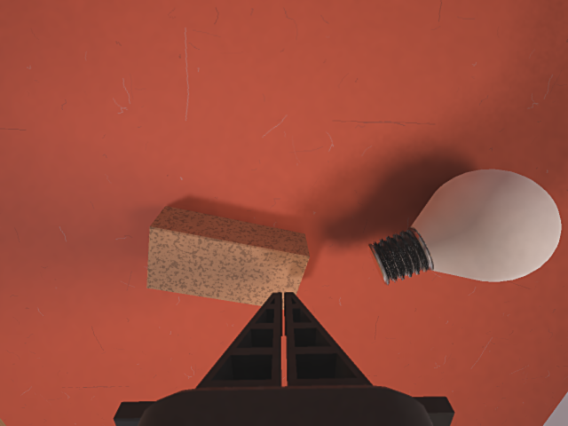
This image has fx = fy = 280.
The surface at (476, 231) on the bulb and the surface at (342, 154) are 7.6 centimetres apart.
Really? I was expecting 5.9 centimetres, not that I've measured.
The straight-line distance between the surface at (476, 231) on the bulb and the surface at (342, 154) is 7.6 centimetres.
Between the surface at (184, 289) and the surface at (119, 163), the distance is 8.1 centimetres.
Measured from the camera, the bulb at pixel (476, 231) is 13.1 centimetres away.
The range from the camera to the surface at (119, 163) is 16 centimetres.
